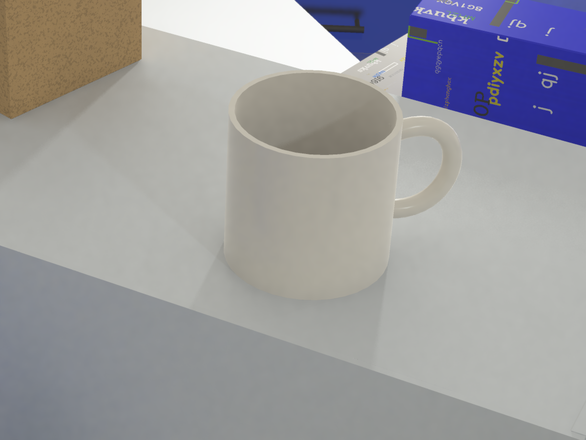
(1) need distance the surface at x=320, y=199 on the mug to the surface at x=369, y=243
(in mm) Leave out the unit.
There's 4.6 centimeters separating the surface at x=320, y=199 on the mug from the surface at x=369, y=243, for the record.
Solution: 46
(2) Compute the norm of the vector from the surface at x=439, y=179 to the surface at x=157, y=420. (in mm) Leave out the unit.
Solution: 204
